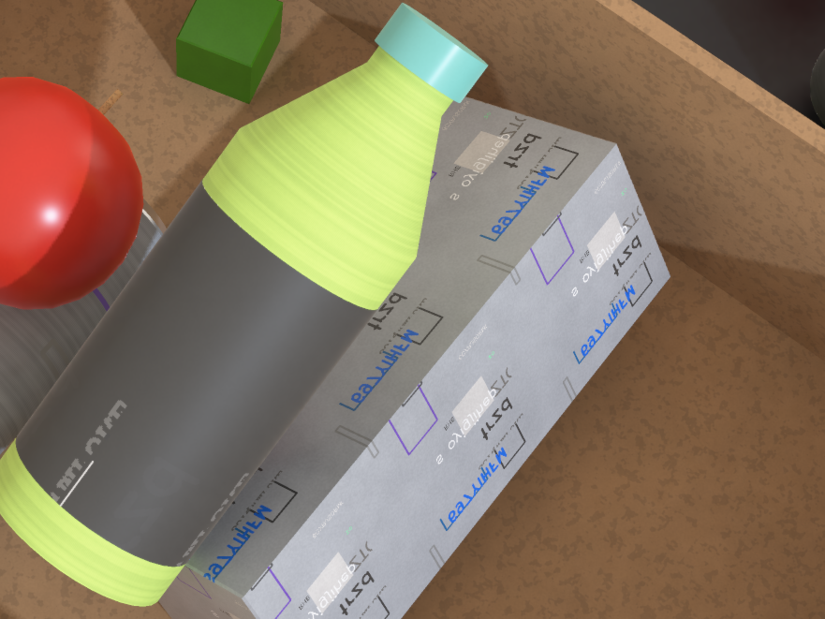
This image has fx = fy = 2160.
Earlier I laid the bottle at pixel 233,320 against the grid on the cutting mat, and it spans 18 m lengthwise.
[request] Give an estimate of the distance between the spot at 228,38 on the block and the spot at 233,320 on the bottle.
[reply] The distance is about 20.8 centimetres.
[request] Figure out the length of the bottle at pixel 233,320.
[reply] 18 m can't be right. It looks like about 18.5 centimetres.
